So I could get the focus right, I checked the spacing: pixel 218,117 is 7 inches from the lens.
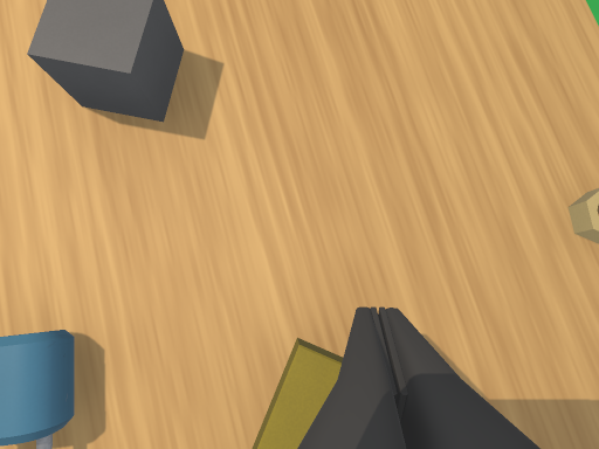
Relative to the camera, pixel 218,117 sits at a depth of 7 inches.
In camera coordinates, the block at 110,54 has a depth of 6 inches.
